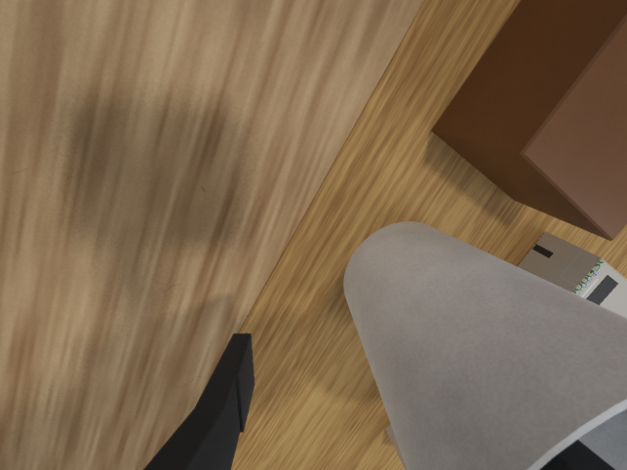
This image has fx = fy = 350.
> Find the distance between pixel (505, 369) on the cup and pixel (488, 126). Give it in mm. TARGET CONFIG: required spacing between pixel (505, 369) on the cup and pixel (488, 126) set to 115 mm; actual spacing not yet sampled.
approx. 77 mm
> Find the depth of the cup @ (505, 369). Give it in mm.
approx. 72 mm
